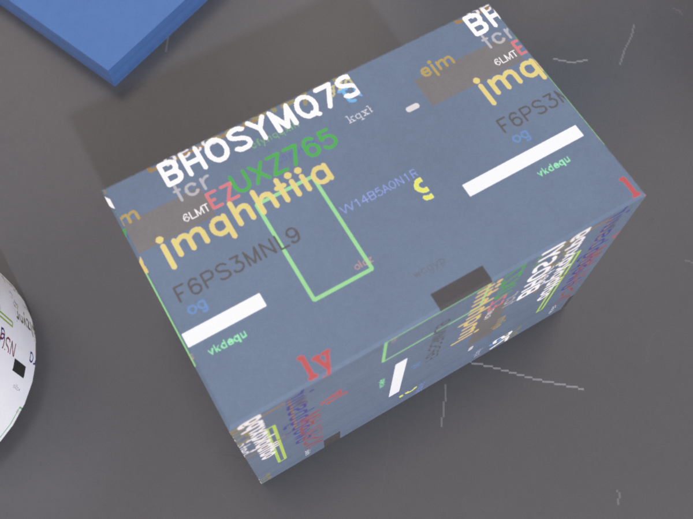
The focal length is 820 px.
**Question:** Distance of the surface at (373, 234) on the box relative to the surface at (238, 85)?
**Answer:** Approx. 0.133m

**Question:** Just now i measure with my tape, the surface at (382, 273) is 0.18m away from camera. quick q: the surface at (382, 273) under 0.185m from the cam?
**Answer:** Yes

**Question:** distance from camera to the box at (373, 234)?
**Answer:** Approx. 0.184m

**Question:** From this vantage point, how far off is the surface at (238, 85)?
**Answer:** Approx. 0.289m

